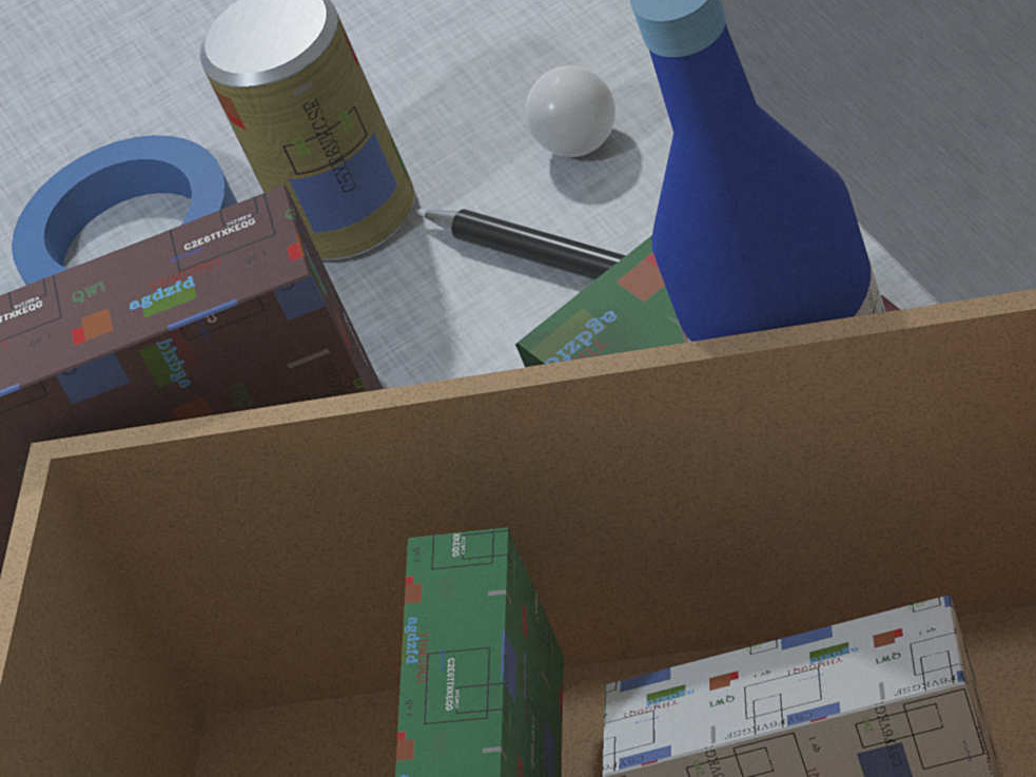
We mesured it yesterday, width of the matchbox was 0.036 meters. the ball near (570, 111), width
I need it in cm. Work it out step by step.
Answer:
Distance from the camera ≈ 149.7 cm
Edge pixels: (525, 111), (614, 111)
Apparent span = 614 - 525 = 89 px
Focal length ≈ 3190 px
Real span = distance from the camera * apparent span / focal length = 149.7 * 89 / 3190 = 4.2 cm
